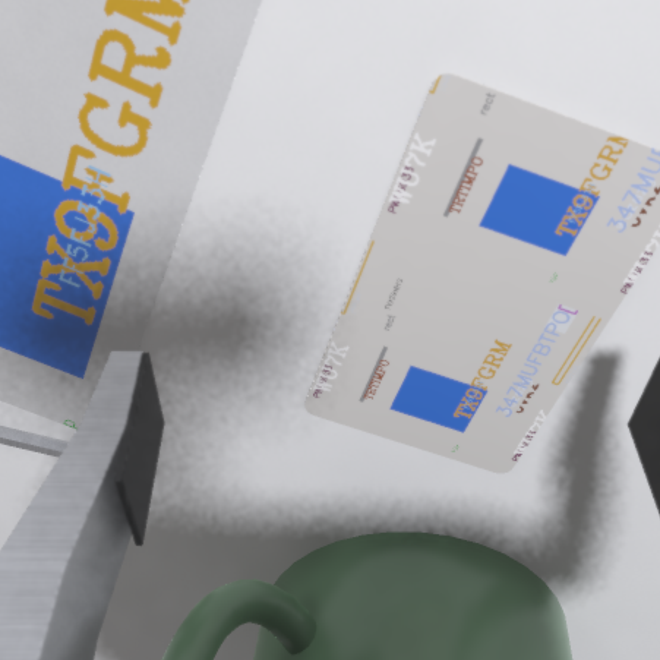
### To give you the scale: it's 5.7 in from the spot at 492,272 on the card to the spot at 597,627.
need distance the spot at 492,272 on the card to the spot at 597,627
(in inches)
5.7 in

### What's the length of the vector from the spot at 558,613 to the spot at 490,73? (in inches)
6.8 in

